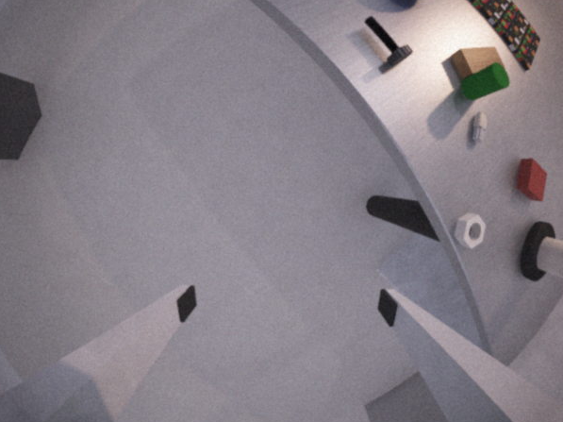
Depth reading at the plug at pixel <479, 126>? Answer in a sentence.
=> The plug at pixel <479, 126> has a depth from the camera of 7.6 in.
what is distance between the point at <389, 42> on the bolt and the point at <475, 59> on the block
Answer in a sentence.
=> Measured in 3D, the distance from the point at <389, 42> on the bolt to the point at <475, 59> on the block is 4.7 in.
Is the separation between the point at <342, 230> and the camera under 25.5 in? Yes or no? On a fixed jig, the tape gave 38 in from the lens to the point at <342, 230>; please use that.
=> no
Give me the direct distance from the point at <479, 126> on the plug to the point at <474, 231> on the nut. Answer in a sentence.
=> In the real scene, the point at <479, 126> on the plug and the point at <474, 231> on the nut are separated by 4.6 in, point to point.
